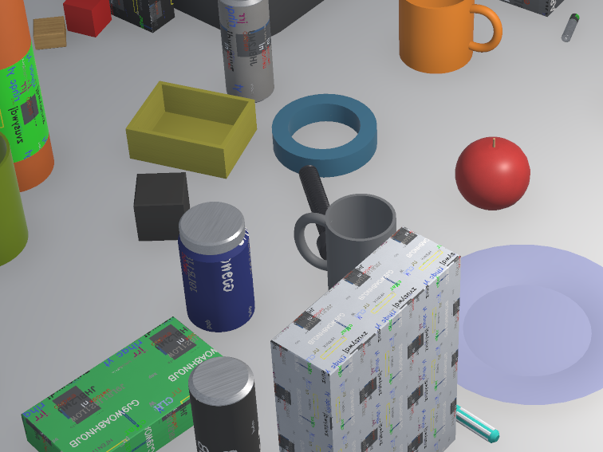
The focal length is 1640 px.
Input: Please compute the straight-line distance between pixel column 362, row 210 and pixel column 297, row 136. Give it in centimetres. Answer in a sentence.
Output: Going straight from pixel column 362, row 210 to pixel column 297, row 136 covers 24 cm.
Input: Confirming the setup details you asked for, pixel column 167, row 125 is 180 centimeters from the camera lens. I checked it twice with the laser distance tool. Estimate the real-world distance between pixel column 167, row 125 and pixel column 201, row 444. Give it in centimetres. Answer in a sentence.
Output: As the crow flies, pixel column 167, row 125 to pixel column 201, row 444 is 53 cm.
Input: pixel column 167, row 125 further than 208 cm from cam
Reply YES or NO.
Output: NO.
